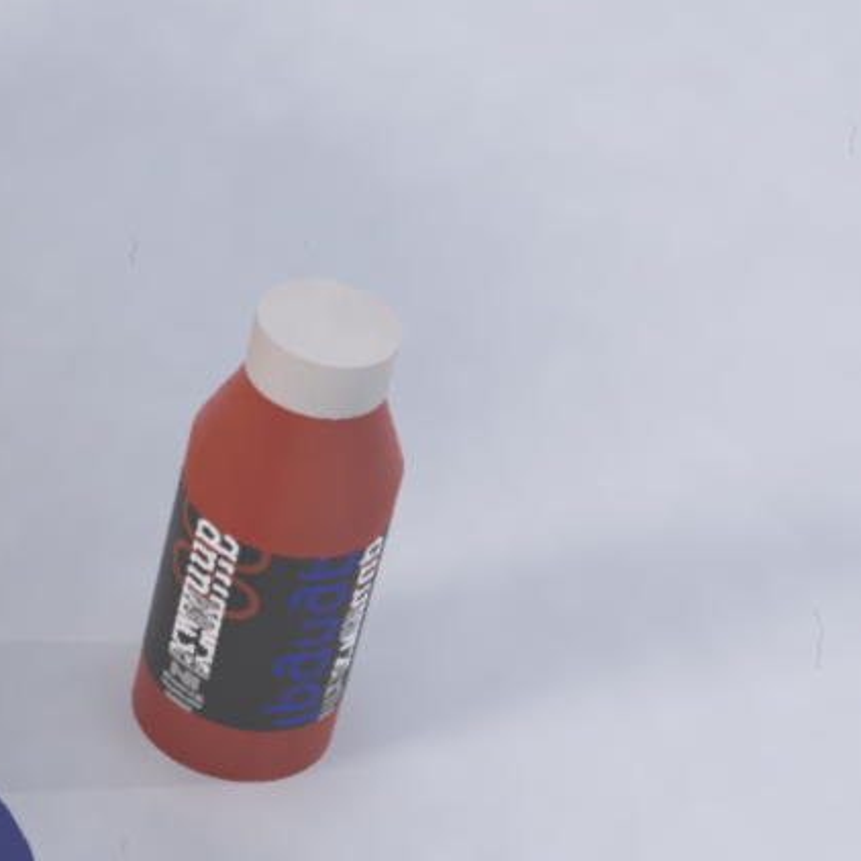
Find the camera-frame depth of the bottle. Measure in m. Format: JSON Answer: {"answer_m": 0.717}
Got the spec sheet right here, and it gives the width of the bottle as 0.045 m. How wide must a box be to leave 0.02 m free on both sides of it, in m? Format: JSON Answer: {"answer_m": 0.085}
